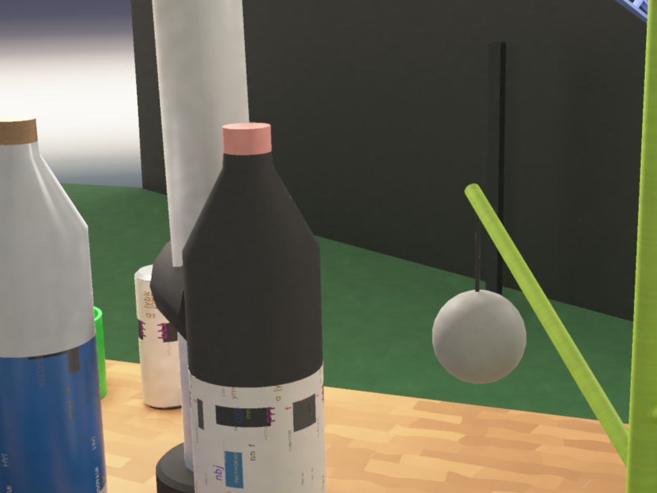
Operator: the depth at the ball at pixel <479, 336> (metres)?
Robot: 0.54 m
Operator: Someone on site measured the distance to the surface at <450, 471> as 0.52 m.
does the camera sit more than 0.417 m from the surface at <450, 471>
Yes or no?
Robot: yes
